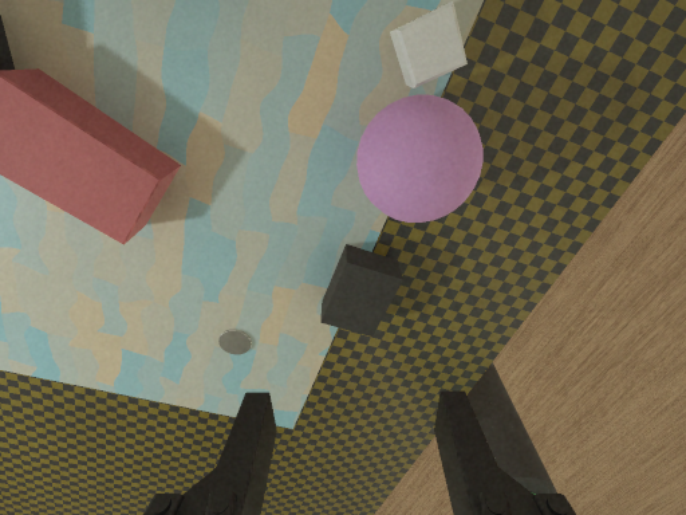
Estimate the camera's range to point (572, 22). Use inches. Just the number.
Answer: 6.4
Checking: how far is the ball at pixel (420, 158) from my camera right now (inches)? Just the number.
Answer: 5.4
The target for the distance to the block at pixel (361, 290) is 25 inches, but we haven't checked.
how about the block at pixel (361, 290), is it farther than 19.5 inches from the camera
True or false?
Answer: False
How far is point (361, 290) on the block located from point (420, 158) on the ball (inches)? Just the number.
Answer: 3.7
